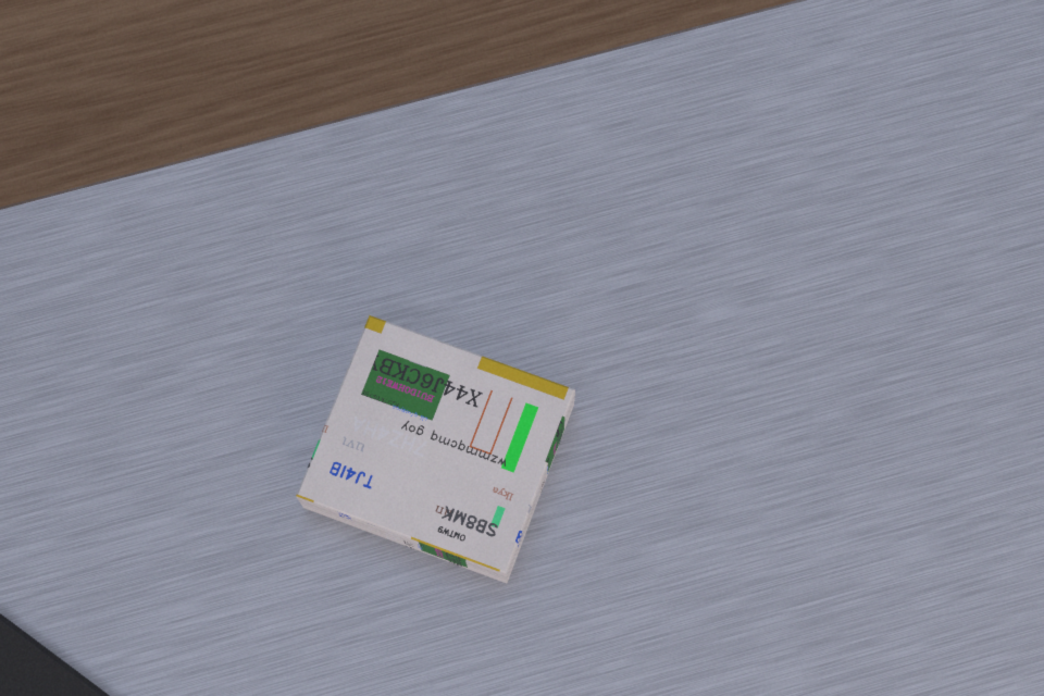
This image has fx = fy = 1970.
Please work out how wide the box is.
The box: about 8.5 centimetres.
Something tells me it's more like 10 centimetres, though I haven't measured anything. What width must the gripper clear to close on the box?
Close to 8.5 centimetres.
